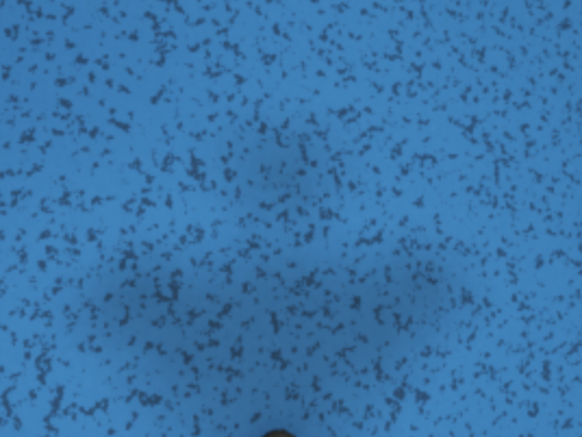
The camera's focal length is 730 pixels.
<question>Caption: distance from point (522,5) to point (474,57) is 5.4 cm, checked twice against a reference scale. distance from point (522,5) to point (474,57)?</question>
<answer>5.4 cm.</answer>
